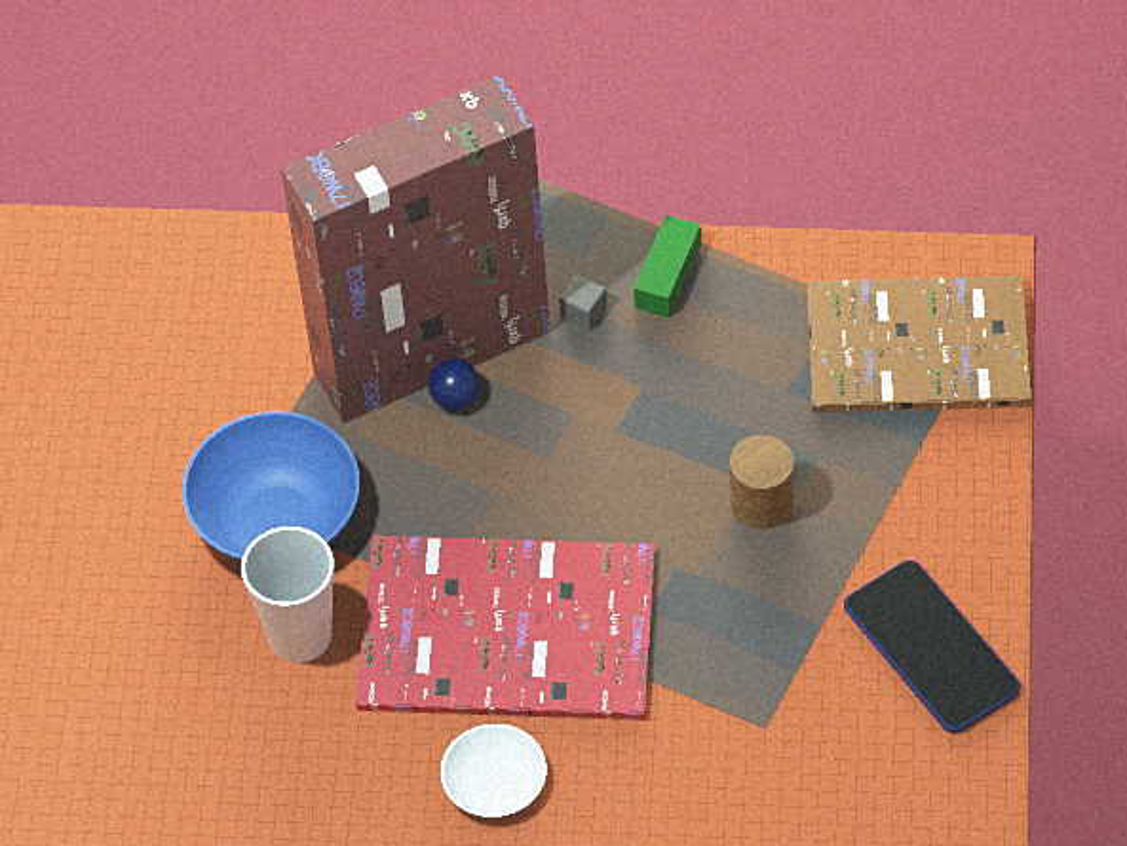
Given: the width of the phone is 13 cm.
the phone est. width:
13 cm
